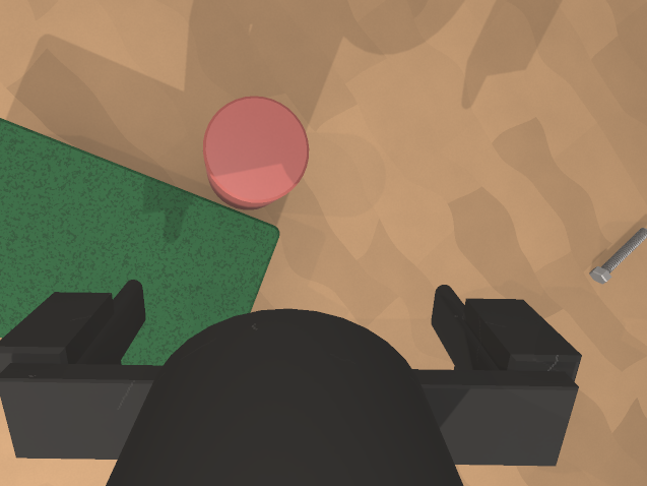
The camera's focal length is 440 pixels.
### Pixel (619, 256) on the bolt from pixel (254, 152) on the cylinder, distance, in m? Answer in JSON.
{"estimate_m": 0.194}

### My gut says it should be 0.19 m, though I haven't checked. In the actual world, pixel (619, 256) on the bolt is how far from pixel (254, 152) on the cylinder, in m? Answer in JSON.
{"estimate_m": 0.194}

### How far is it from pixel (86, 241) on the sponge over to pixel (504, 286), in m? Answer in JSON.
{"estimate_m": 0.189}

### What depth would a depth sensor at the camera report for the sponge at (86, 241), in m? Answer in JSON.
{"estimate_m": 0.153}

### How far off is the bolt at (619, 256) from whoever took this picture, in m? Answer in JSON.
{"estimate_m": 0.232}

